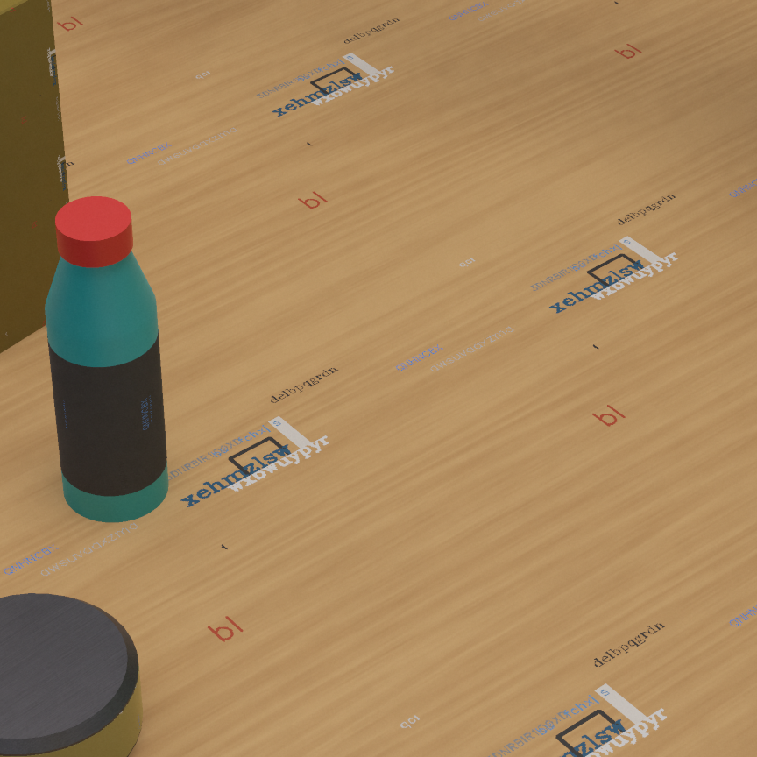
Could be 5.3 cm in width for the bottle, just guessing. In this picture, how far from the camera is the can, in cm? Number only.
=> 100
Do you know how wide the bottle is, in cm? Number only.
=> 4.4
